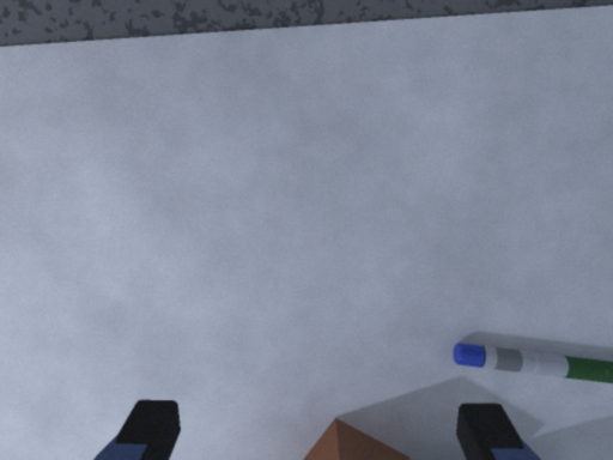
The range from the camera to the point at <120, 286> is 10 inches.
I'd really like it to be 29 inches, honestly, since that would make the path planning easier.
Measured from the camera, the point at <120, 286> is 10 inches away.
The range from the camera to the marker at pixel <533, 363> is 10 inches.
